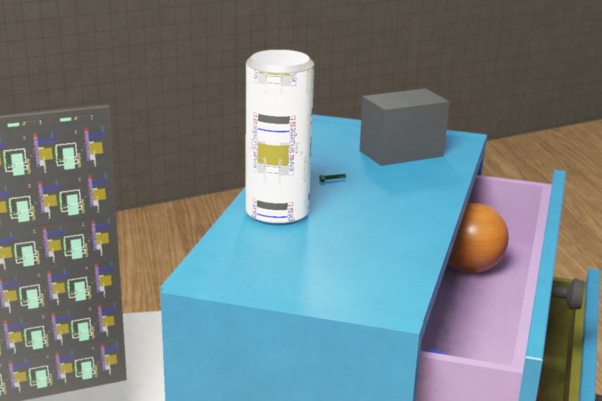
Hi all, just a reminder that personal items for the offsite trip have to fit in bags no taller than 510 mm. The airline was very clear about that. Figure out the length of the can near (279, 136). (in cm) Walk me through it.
Depth ≈ 82.8 cm
Edges: (279, 225), (280, 50)
Span in the image = √((280 − 279)² + (225 − 50)²) = 175 px
Focal length ≈ 1030 px
Actual span = depth × span in the image ÷ focal length = 82.8 × 175 ÷ 1030 = 14.1 cm
